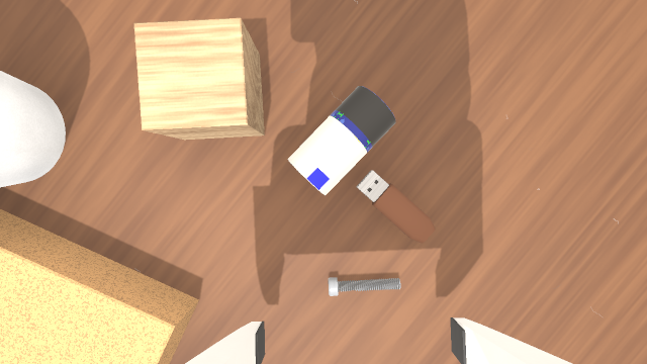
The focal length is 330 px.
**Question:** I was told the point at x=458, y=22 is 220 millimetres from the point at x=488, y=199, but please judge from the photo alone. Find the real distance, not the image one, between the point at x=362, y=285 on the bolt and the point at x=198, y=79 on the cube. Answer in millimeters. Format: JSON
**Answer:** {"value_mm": 125}

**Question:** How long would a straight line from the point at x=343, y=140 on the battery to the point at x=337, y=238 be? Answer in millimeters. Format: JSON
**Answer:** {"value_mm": 57}

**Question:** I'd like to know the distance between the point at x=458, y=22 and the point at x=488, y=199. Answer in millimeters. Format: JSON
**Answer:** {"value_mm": 96}

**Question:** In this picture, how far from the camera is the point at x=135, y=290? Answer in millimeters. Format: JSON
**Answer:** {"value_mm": 158}

